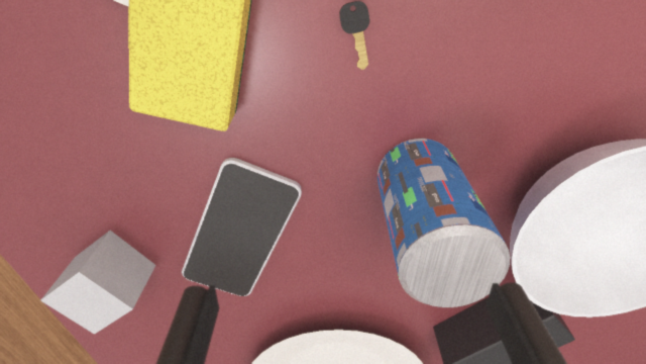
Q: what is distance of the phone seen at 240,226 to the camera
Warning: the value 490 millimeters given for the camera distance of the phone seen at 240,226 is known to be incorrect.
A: around 360 millimeters
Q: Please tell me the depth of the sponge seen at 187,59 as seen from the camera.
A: around 255 millimeters
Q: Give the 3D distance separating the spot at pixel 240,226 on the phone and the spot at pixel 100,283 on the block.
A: around 125 millimeters
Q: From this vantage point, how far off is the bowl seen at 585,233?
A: around 366 millimeters
